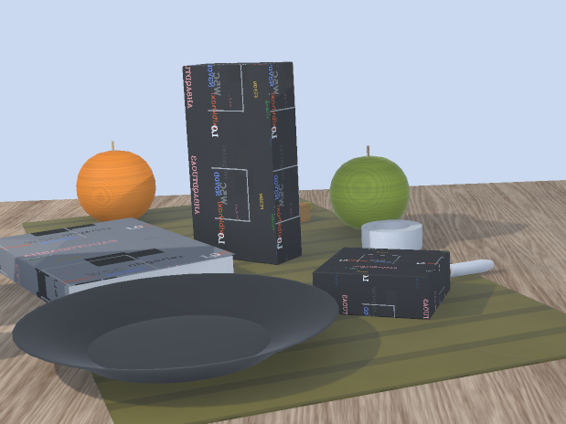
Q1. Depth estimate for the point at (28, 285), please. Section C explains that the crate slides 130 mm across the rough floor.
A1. It's about 768 mm away.

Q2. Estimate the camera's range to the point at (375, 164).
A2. Looks like 902 mm.

